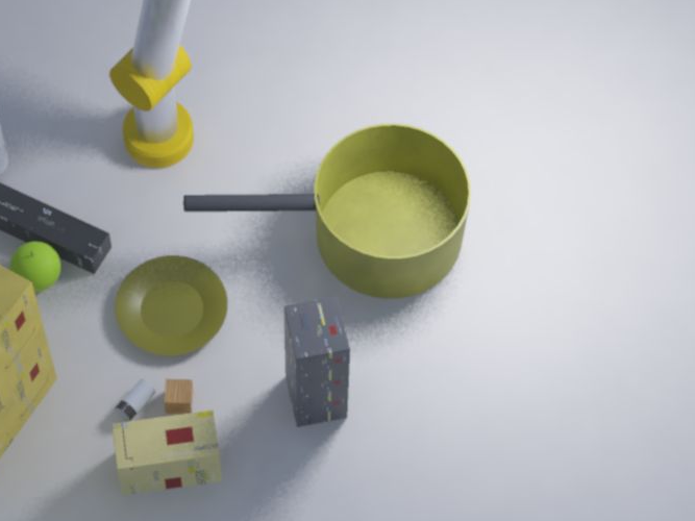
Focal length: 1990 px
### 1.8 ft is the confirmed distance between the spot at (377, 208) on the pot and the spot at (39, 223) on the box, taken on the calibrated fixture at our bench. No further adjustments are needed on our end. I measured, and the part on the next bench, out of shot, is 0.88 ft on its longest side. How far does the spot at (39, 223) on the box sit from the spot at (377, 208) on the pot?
1.8 ft.

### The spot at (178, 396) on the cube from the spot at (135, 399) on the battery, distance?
Roughly 0.2 ft.

